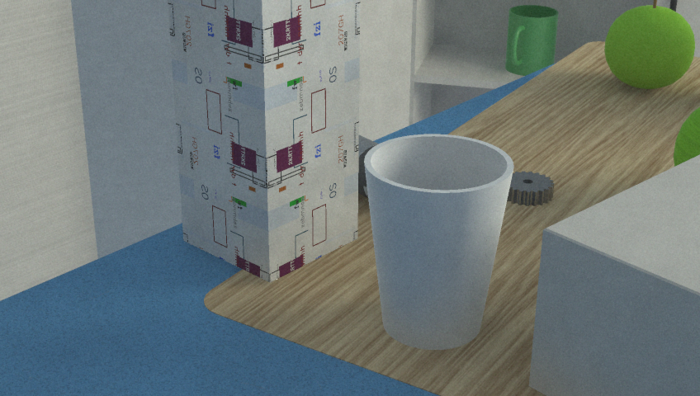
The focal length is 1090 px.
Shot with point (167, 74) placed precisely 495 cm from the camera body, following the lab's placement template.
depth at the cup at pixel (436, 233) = 66 cm
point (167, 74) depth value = 495 cm
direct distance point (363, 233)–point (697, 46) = 194 cm
